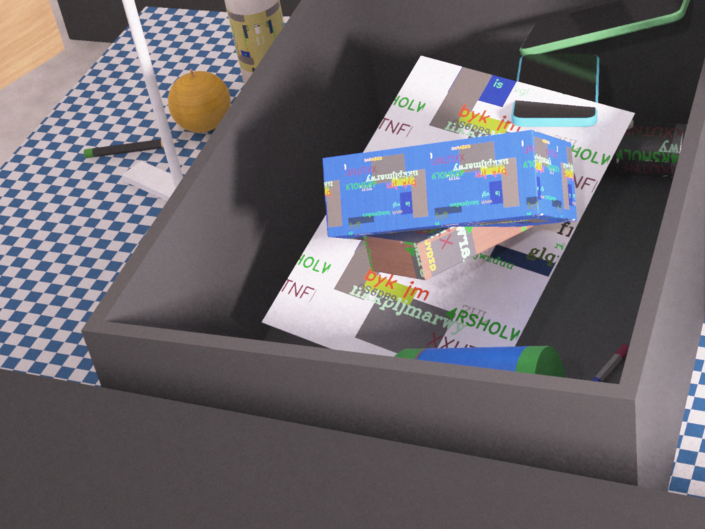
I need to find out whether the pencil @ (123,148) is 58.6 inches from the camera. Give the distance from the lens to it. 63 inches
